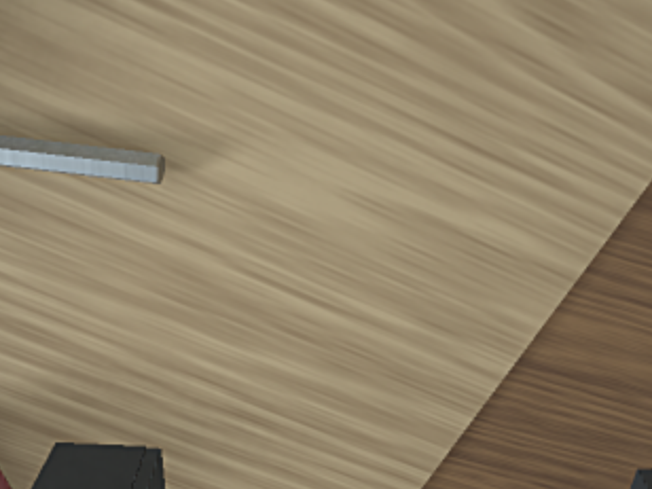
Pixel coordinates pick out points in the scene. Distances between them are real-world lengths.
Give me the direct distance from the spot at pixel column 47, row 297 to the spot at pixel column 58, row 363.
Around 0.019 metres
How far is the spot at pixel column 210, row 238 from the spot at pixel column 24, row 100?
Around 0.047 metres
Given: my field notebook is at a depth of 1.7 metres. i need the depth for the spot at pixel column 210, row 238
Around 0.147 metres
